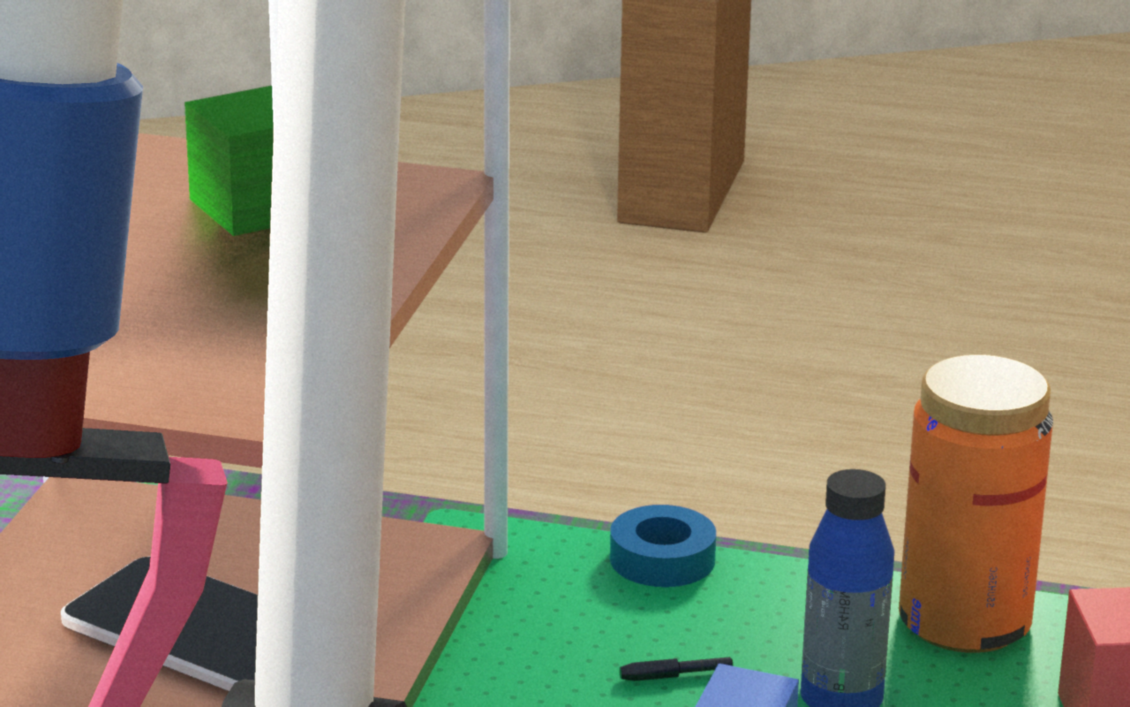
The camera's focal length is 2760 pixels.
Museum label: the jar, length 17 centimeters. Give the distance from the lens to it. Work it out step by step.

True span: about 17.0 cm, as given
Opposite edges: (960, 651), (989, 356)
Apparent span = sqrt((989 - 960)^2 + (651 - 356)^2) = 296 px
Depth = focal length * true span / apparent span = 2760 * 17.0 / 296 = 158.5 cm
